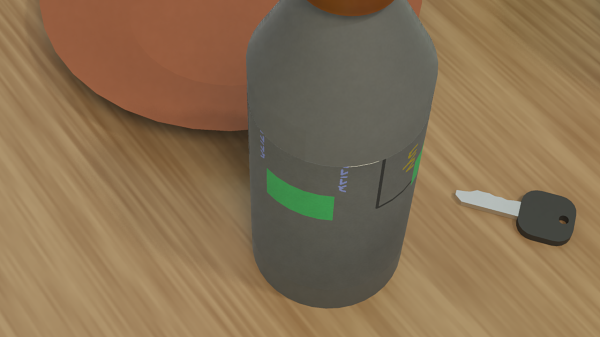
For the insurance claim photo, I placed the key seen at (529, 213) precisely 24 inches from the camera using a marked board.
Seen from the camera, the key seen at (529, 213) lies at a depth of 24 inches.
